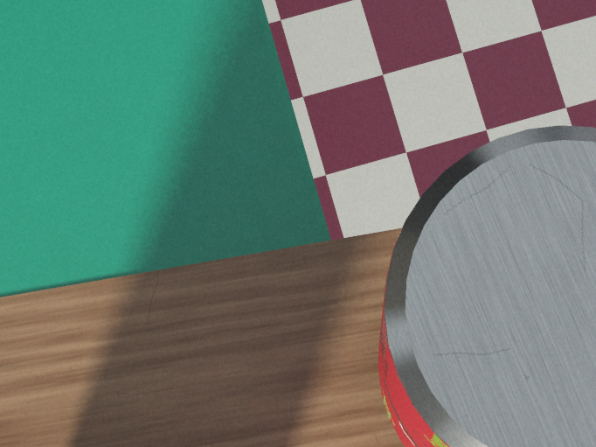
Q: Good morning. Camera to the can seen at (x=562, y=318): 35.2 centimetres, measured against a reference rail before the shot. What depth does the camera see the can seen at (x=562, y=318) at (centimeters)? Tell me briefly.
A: Depth: 35.2 cm.
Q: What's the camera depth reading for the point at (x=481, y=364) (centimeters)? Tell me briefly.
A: 35.1 cm from the camera.
